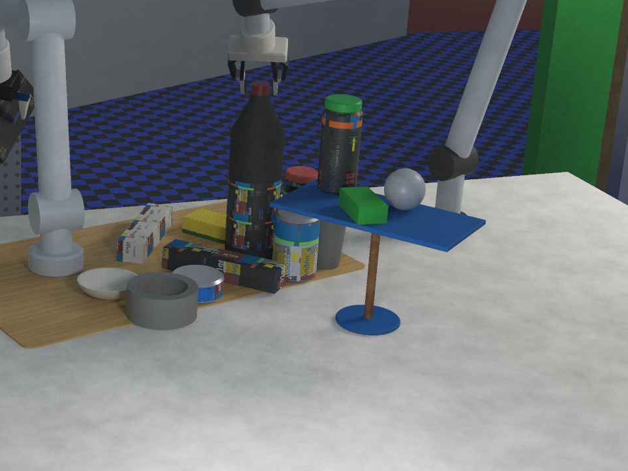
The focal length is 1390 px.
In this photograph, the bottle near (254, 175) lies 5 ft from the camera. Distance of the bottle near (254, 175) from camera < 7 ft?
yes
